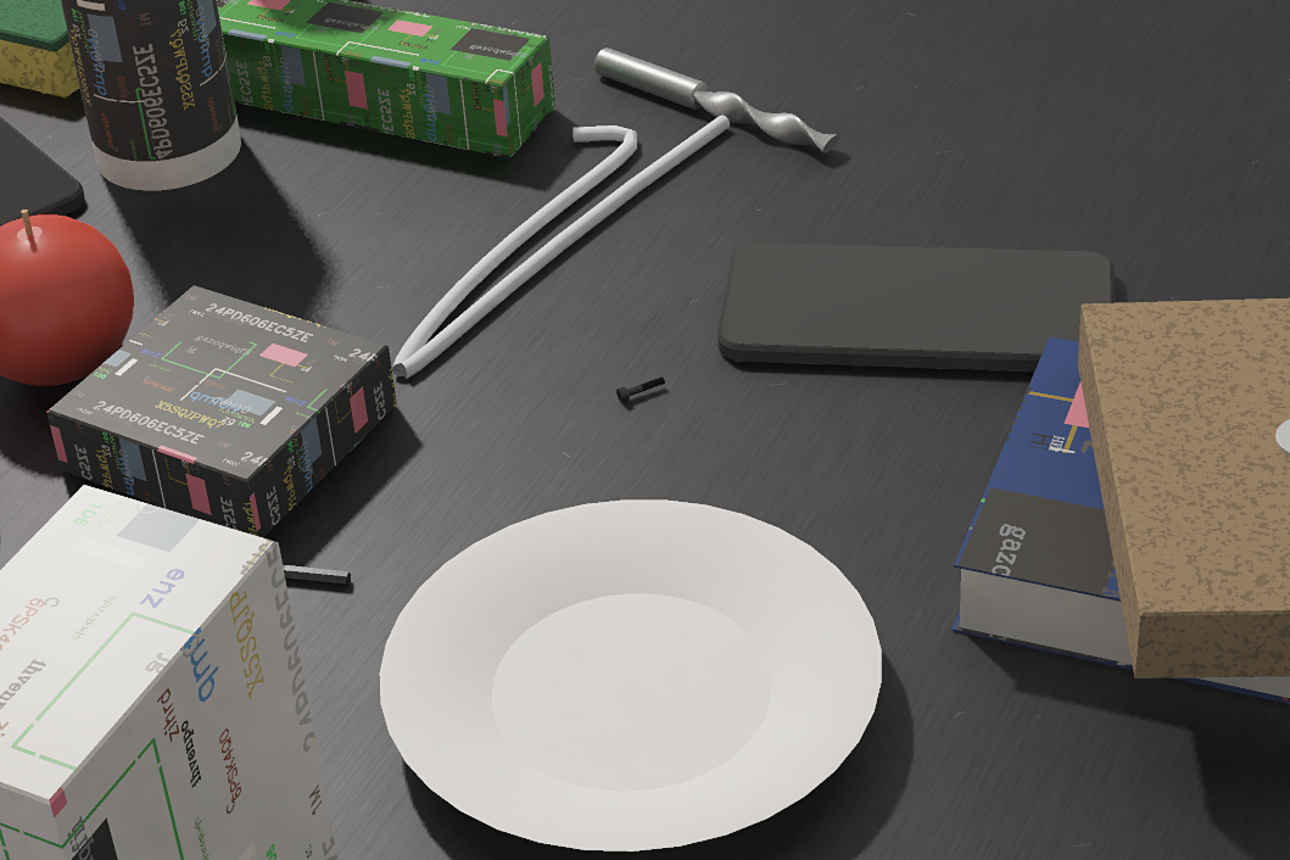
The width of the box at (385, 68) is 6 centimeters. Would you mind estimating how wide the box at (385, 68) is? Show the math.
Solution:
Physical size ≈ 6.0 cm (from the question)
There's nothing to calculate: the width is 6.0 cm.
